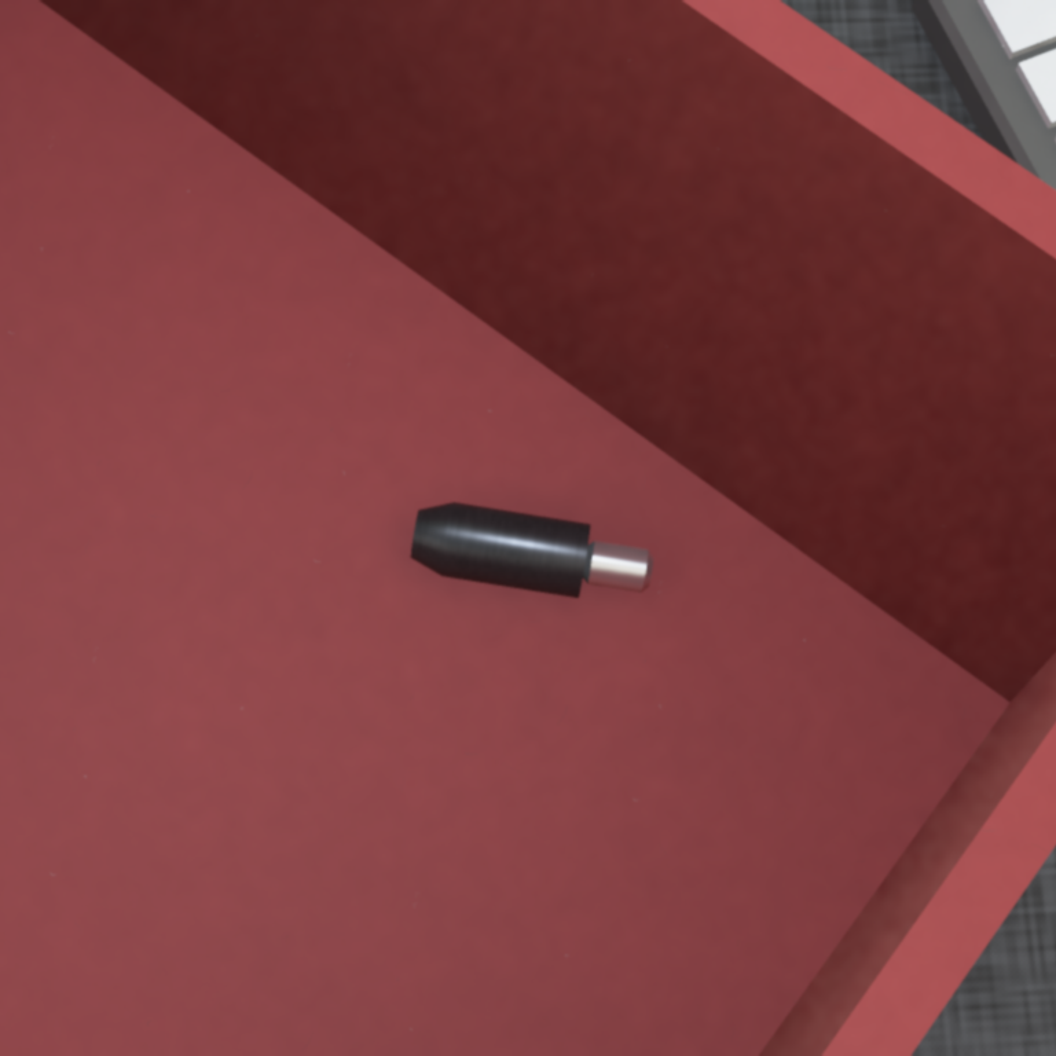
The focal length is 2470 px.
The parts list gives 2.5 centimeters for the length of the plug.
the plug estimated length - 2.5 centimeters
